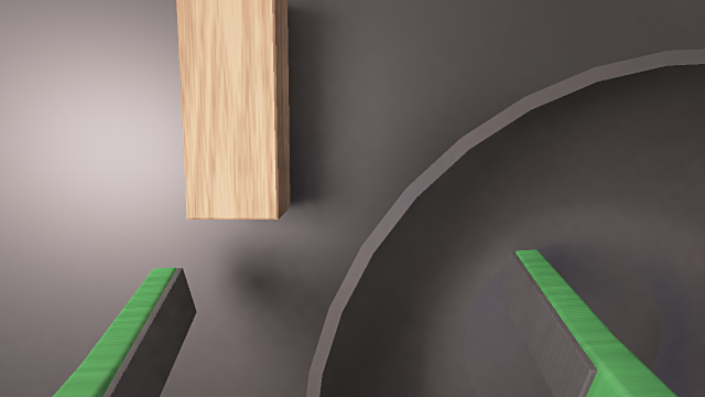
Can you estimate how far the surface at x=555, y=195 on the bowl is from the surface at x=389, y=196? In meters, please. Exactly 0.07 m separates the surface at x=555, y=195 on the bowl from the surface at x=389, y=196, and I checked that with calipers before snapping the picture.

0.07 m

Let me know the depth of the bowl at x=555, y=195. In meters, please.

approximately 0.157 m

